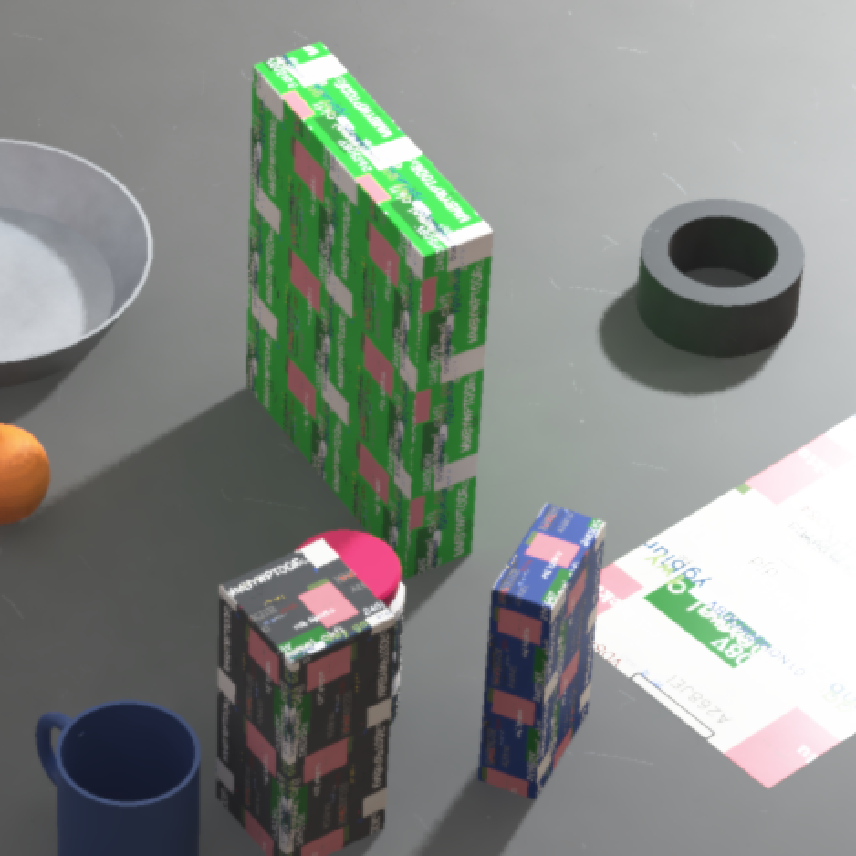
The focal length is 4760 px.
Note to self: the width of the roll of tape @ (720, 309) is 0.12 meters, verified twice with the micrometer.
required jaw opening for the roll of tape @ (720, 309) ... 0.12 meters
